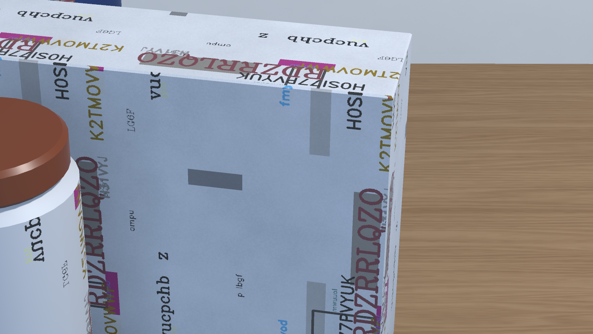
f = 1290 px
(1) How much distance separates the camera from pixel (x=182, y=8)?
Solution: 1004 millimetres
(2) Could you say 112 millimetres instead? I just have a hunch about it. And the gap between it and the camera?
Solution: 1004 millimetres
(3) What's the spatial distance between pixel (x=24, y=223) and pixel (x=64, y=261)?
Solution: 29 millimetres
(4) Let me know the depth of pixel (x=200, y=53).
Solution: 518 millimetres
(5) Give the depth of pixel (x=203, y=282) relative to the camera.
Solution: 547 millimetres
